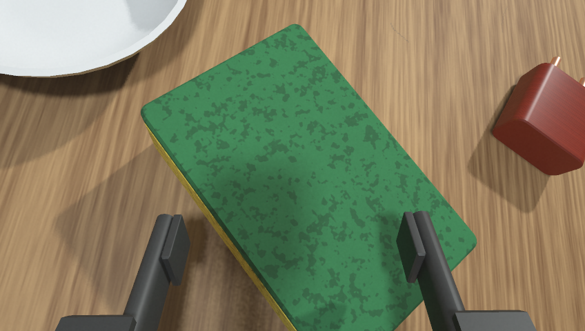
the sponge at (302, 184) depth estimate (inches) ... 5.1
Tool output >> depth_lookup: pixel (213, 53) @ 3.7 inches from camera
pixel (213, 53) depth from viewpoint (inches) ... 3.7
